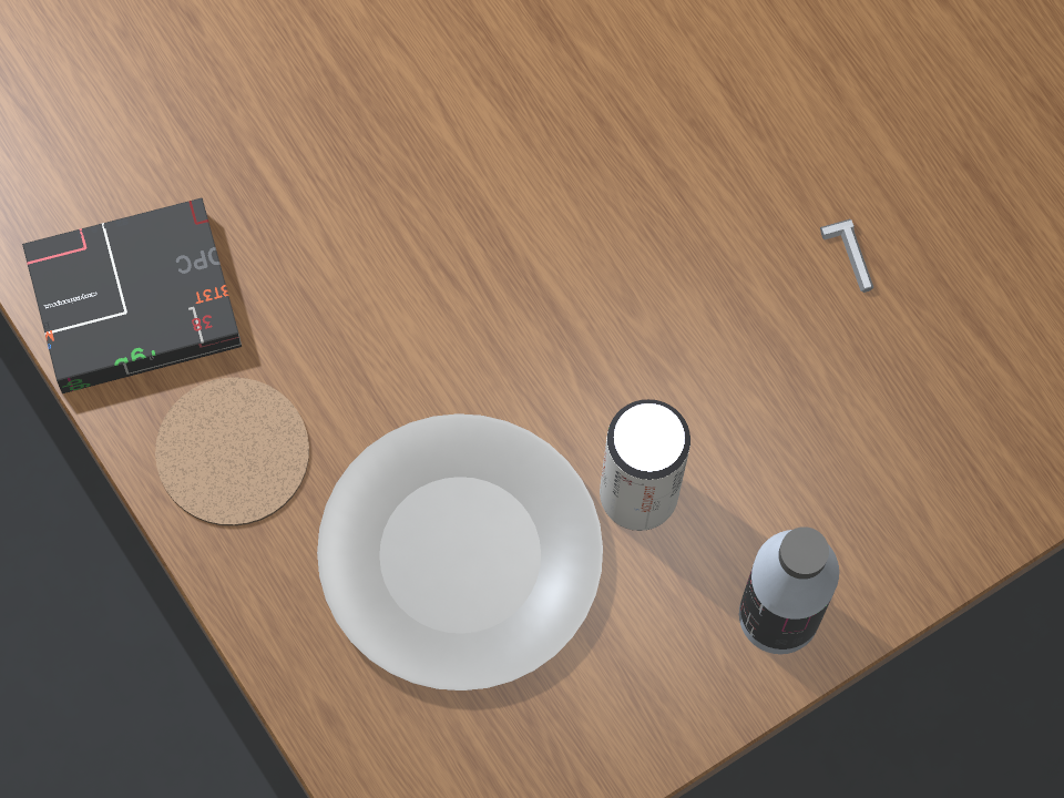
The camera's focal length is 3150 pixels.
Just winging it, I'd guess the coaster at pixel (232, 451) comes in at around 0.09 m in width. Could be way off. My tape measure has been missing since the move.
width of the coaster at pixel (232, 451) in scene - 0.1 m
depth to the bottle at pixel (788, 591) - 1.96 m
